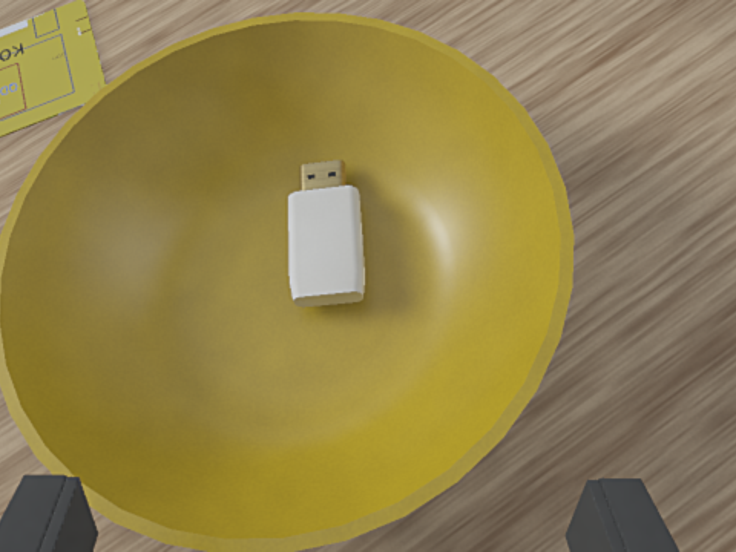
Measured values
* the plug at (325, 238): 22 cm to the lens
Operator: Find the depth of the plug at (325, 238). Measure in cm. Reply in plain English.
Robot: That's 22 cm.
